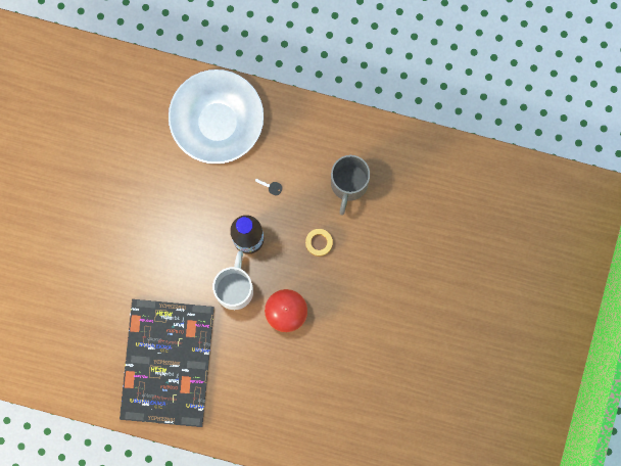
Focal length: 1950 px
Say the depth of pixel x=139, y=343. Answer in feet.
12.4
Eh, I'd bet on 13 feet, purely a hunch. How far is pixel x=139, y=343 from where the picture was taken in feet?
12.4
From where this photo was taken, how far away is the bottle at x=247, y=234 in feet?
11.8
